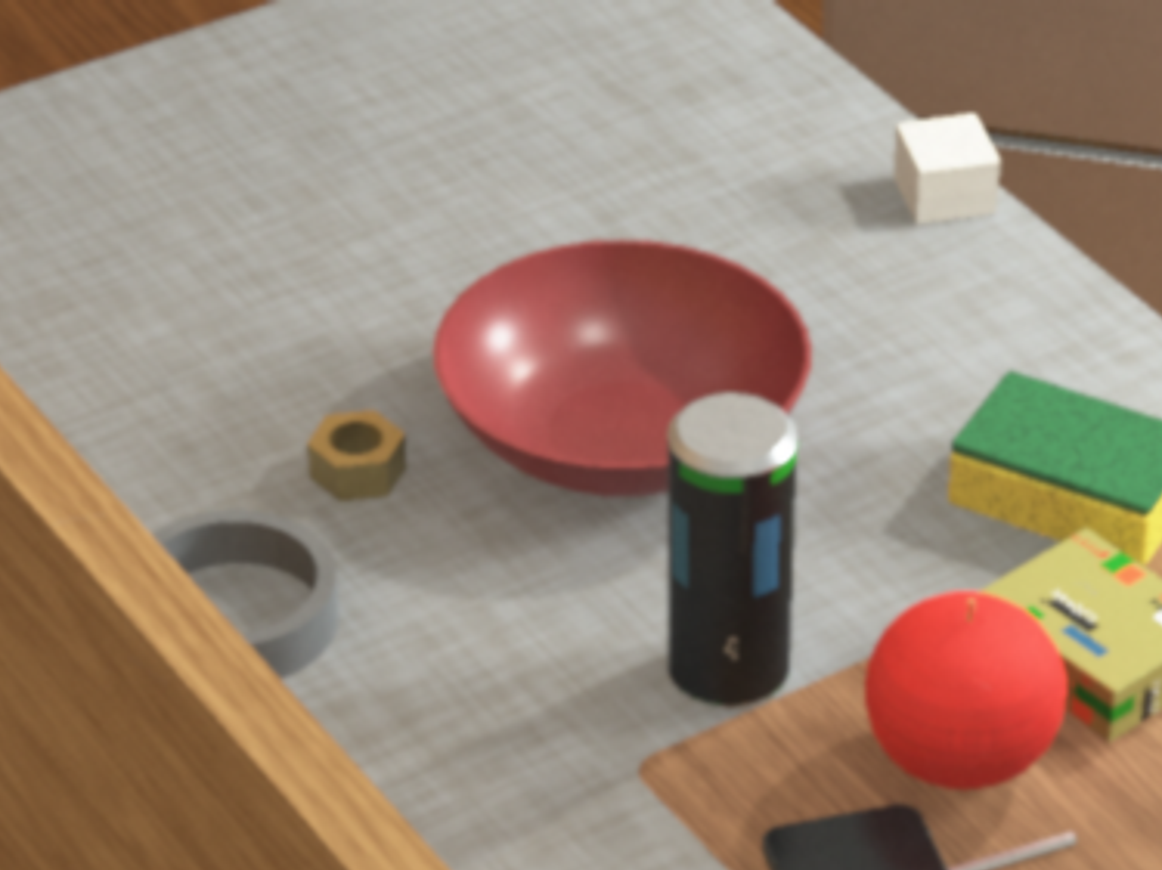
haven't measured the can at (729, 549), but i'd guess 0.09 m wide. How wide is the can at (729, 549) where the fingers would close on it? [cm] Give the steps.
Distance: about 165.0 cm
Opposite edges: (667, 551), (791, 551)
Size in pixels = 791 - 667 = 124 px
Focal length: about 3980 px
Actual size = distance * size in pixels / focal length = 165.0 * 124 / 3980 = 5.1 cm
